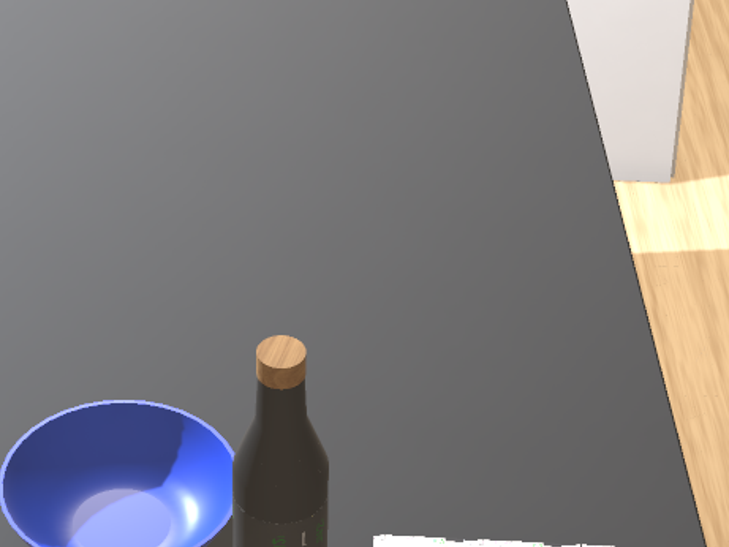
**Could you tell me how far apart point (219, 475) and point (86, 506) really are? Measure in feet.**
~0.3 feet

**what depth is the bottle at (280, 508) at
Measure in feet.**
I'd estimate 6.1 feet.

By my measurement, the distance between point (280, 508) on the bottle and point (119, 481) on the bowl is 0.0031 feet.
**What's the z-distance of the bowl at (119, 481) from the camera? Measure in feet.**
I'd say 6.7 feet.

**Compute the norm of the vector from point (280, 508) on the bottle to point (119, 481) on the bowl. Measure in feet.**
0.0031 feet can't be right. It looks like about 0.7 feet.

